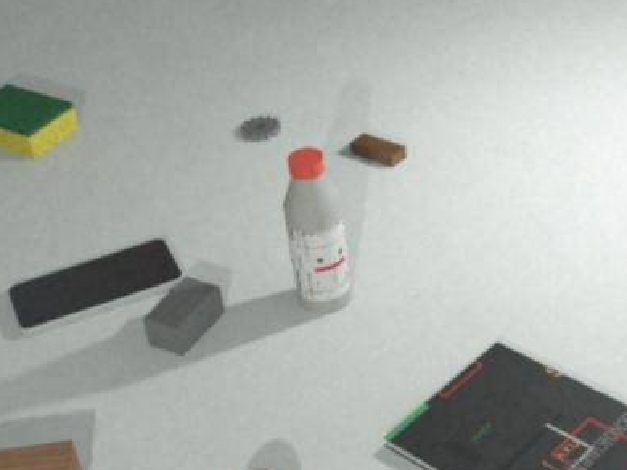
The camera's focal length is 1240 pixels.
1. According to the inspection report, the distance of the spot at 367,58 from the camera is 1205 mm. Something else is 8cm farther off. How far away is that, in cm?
That comes to 128.5cm.
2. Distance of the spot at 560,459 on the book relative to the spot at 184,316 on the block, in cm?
27.7cm
